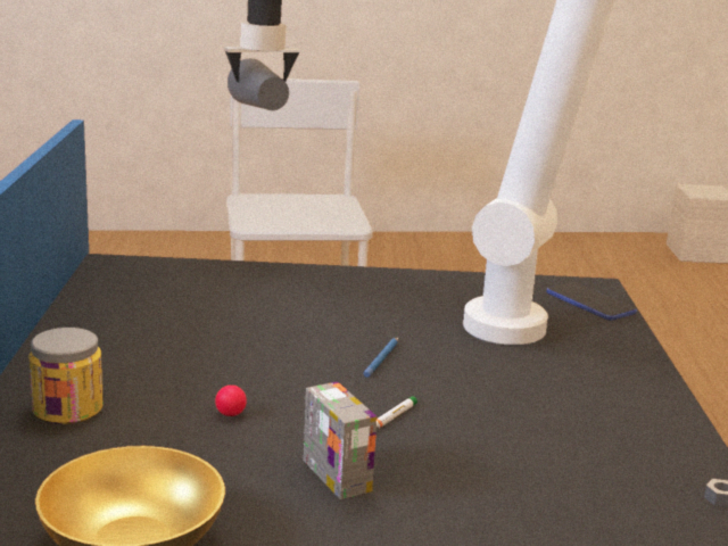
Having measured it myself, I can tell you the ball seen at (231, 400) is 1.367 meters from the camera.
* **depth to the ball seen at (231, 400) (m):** 1.367
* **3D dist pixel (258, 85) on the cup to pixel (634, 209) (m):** 3.496
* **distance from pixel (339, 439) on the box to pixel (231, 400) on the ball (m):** 0.222
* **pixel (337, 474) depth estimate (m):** 1.215
